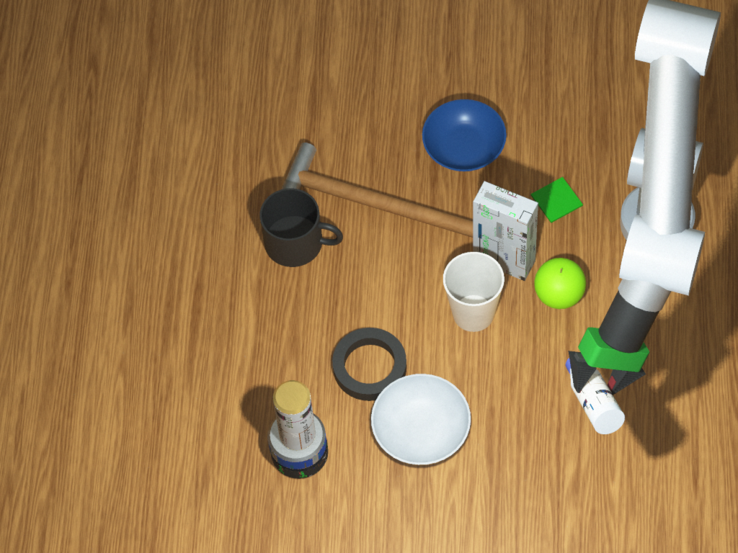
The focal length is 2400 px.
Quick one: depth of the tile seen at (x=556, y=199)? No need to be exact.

Close to 3.7 metres.

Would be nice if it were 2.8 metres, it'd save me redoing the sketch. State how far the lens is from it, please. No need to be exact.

3.7 metres.

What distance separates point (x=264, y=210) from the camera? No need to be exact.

3.7 metres from the camera.

